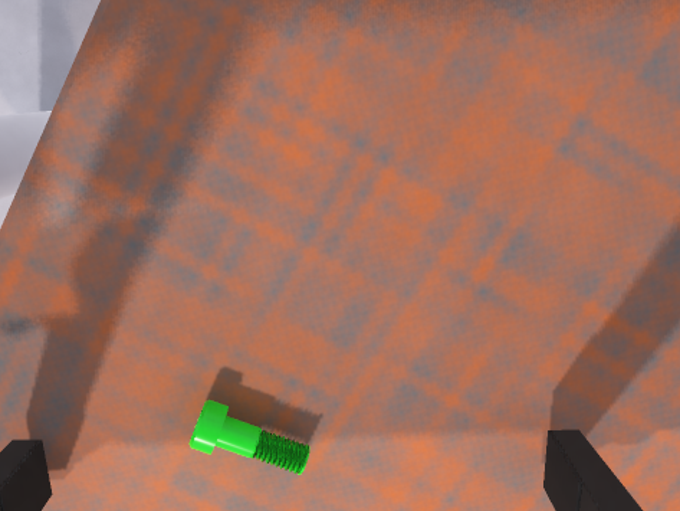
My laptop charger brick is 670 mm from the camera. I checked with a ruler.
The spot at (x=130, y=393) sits 117 mm from the camera.
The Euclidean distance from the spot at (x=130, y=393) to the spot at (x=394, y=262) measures 57 mm.
